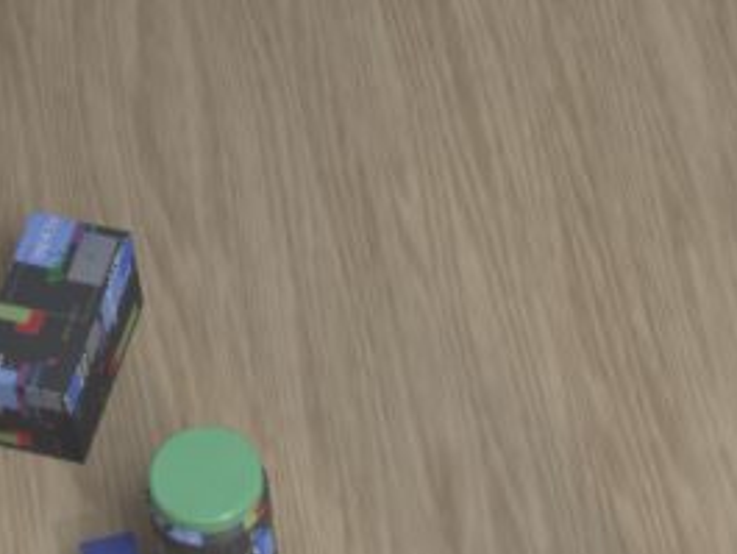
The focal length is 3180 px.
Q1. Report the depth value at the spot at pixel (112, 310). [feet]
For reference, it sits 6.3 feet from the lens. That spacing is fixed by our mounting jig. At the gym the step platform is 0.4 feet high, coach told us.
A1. No need to estimate: it's 6.3 feet.

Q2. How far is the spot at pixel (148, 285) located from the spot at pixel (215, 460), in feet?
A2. Straight line: 0.8 feet.

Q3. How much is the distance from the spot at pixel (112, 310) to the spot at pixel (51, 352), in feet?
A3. Straight line: 0.2 feet.

